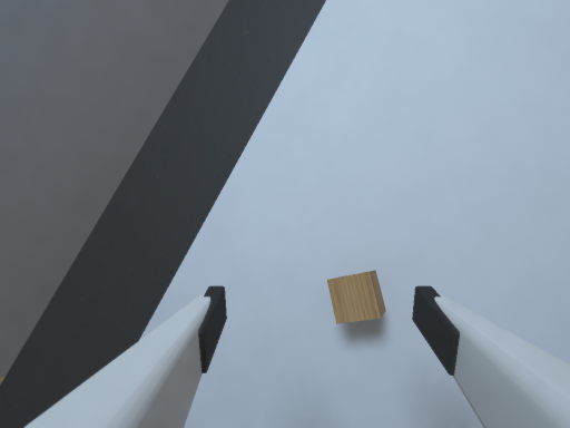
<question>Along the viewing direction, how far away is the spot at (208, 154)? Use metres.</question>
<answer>0.297</answer>
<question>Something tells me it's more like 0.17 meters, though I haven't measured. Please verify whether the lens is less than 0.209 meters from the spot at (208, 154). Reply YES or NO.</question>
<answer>NO</answer>
